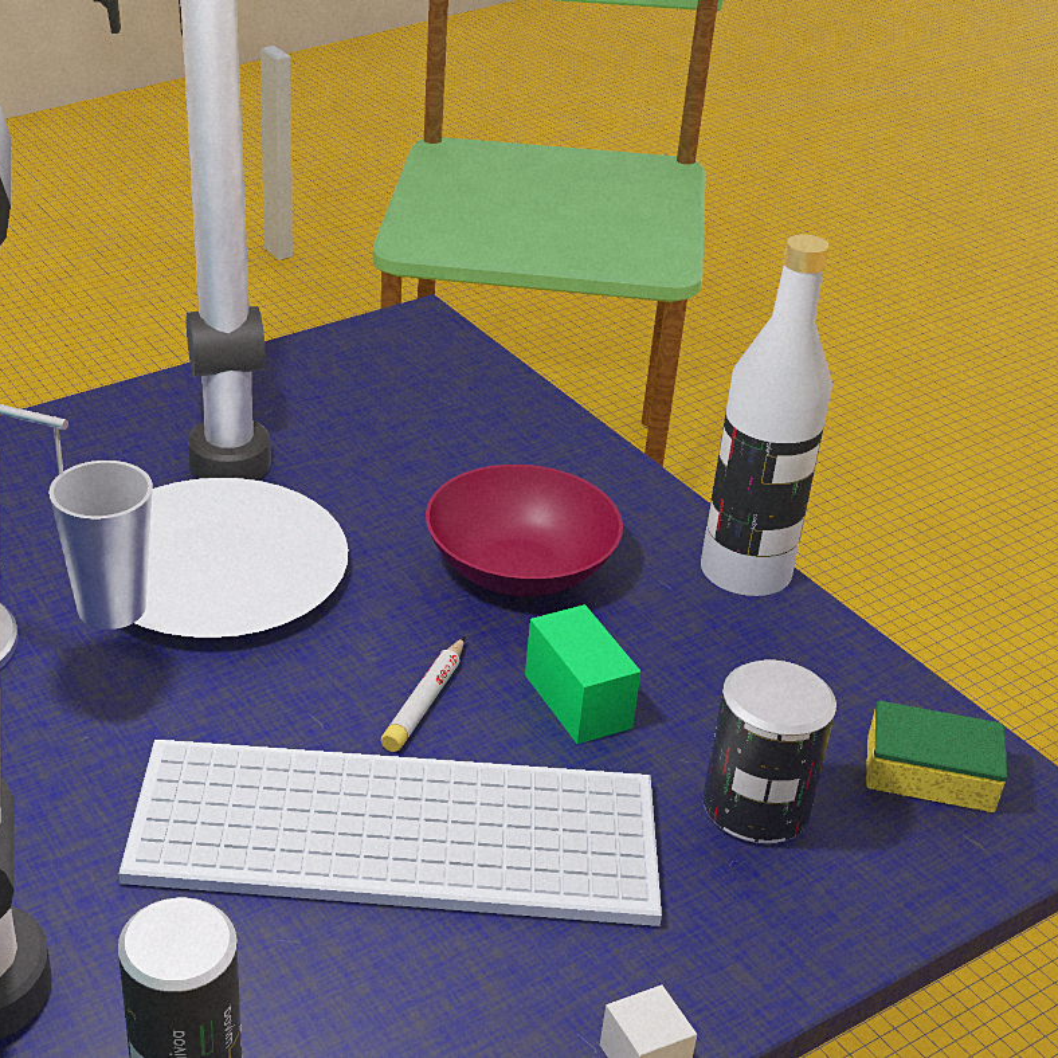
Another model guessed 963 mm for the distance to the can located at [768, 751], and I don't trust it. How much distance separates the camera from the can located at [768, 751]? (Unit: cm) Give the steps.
Real size: about 12.6 cm
Edge pixels: (745, 840), (788, 662)
Apparent size = sqrt((788 - 745)^2 + (840 - 662)^2) = 183 px
Focal length: about 1660 px
Distance = focal length * real size / apparent size = 1660 * 12.6 / 183 = 114.3 cm
